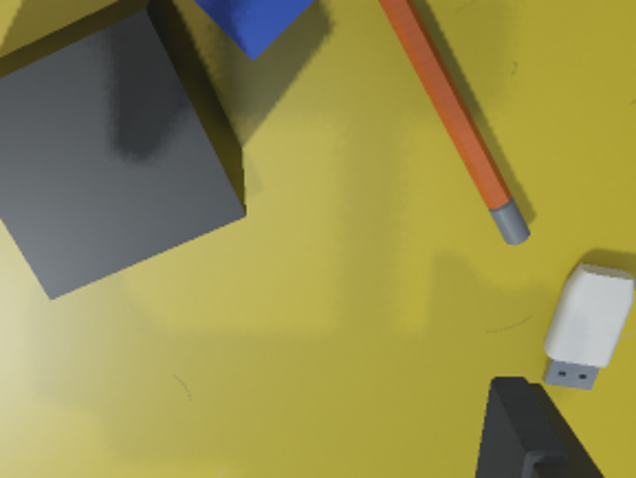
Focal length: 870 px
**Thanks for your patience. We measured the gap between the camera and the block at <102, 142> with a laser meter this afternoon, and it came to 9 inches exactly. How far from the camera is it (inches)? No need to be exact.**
9 inches.

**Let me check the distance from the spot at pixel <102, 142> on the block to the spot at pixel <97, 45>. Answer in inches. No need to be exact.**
1 inch.

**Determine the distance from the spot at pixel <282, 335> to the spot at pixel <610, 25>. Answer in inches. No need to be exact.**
6 inches.

